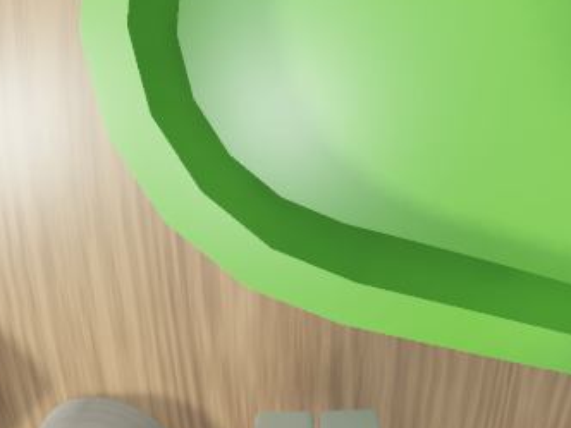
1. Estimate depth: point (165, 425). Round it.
The range from the camera to point (165, 425) is 12 cm.
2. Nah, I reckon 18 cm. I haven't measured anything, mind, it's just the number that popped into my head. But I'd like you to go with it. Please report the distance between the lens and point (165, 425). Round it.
The range from the camera to point (165, 425) is 12 cm.
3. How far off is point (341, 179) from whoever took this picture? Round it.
The camera is separated from point (341, 179) by 10 cm.
